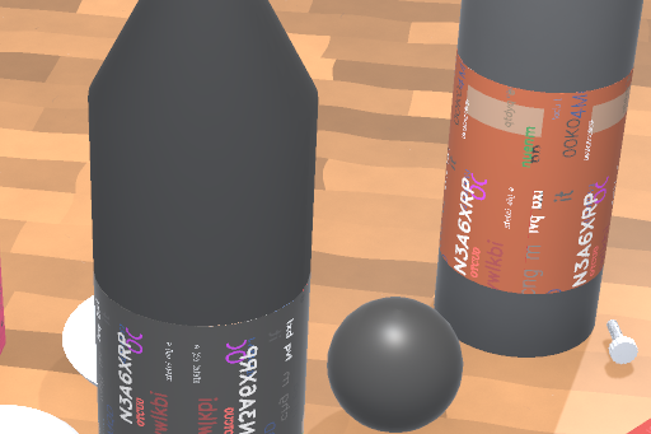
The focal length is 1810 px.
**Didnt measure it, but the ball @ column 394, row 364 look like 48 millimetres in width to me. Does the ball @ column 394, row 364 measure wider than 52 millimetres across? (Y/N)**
Y

